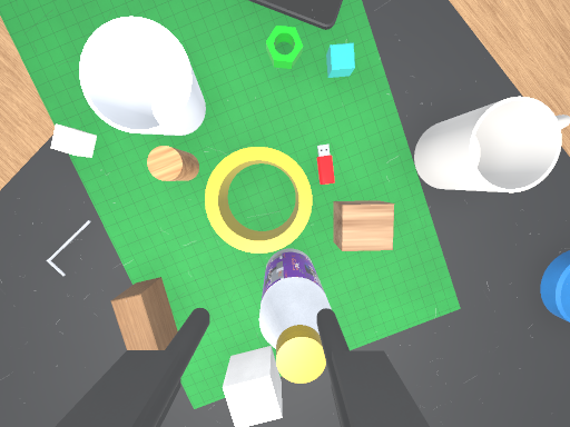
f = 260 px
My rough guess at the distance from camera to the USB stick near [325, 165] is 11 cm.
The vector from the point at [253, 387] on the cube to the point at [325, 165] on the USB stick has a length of 24.2 cm.
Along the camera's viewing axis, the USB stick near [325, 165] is 28.2 cm out.
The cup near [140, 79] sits 24.9 cm from the camera.
